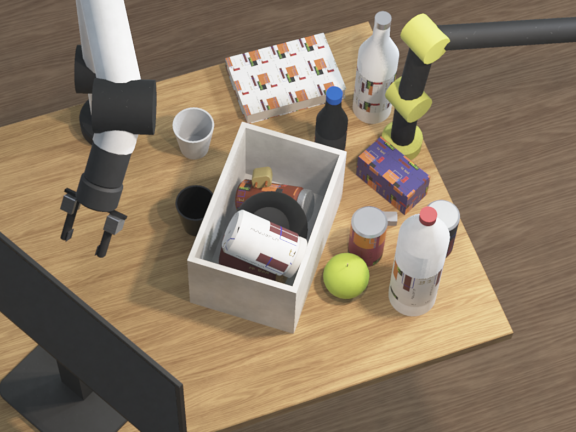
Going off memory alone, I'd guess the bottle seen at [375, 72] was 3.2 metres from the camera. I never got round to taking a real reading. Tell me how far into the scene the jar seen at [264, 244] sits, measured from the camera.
2.87 metres

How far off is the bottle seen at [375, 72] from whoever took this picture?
3.07 metres

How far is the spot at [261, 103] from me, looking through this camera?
3.2 metres

